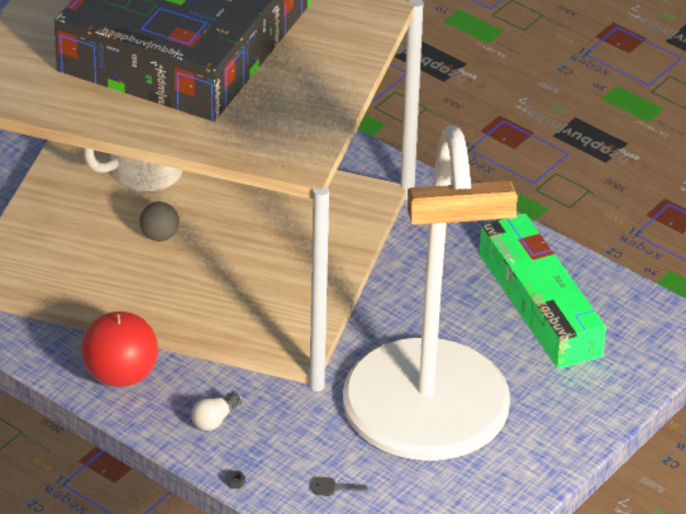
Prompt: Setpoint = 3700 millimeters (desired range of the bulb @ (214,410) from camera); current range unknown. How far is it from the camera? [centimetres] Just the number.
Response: 302

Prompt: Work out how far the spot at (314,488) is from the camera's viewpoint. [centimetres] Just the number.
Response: 298

